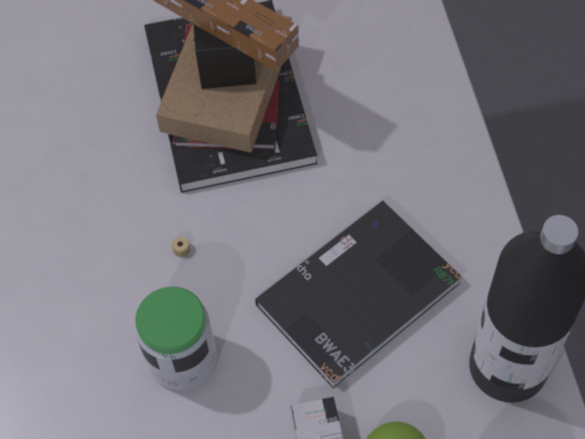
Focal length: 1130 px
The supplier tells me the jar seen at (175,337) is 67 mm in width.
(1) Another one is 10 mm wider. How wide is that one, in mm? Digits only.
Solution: 77
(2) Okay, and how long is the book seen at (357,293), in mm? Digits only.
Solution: 177
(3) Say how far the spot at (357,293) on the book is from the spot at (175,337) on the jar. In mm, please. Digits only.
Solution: 206
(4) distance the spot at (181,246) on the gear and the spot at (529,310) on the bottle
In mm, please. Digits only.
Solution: 403
